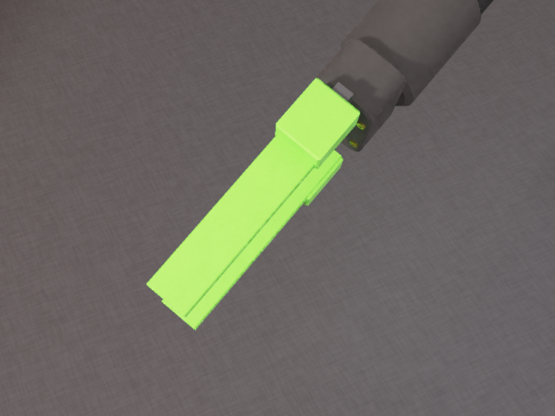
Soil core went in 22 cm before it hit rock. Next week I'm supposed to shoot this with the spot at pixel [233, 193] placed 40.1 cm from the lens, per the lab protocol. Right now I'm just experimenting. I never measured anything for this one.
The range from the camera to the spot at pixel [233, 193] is 43.8 cm.
